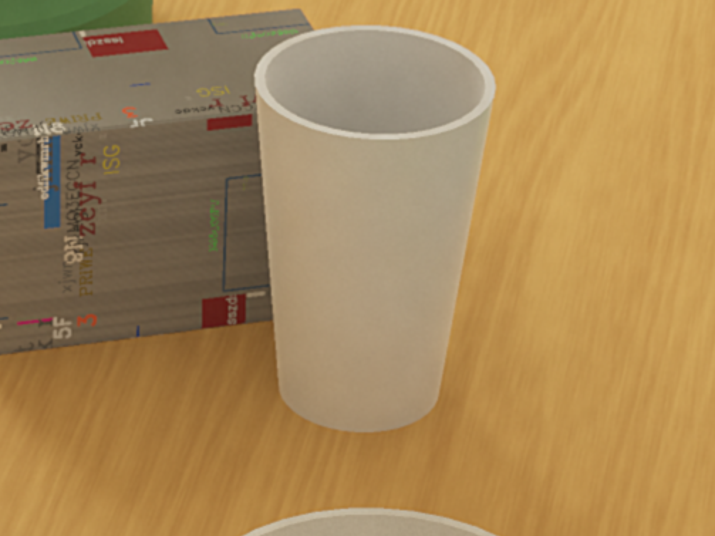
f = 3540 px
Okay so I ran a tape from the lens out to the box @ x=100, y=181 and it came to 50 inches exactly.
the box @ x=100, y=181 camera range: 50 inches
